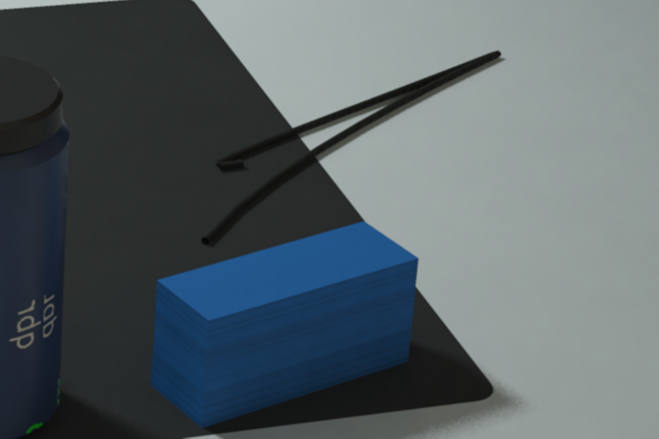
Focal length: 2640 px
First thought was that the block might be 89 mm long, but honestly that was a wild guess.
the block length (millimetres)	123
